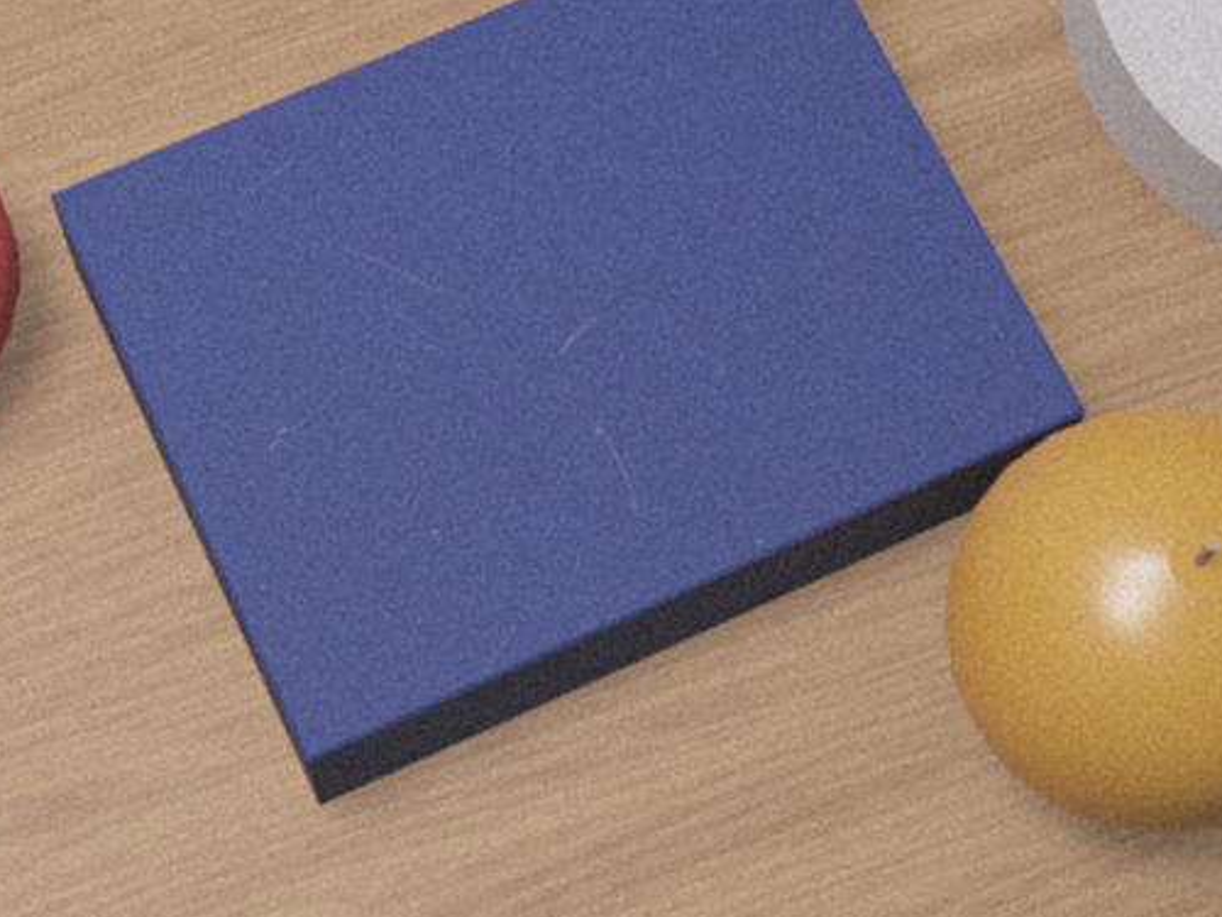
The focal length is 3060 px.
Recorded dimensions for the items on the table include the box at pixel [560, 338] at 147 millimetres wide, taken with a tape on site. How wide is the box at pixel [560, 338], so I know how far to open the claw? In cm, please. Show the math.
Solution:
Real span ≈ 14.7 cm (your figure)
No estimate is needed, so the answer is 14.7 cm.
